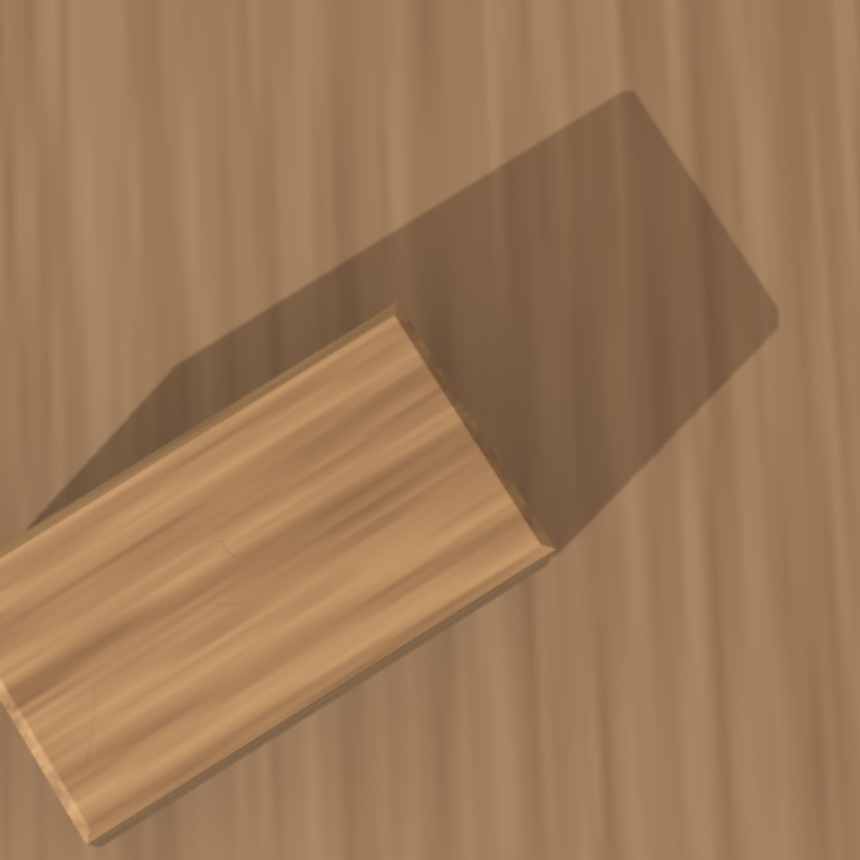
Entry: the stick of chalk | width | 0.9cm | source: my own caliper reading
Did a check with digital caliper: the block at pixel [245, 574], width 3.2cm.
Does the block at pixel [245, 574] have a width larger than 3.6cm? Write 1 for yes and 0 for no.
0
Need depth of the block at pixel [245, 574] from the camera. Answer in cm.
32.2cm.
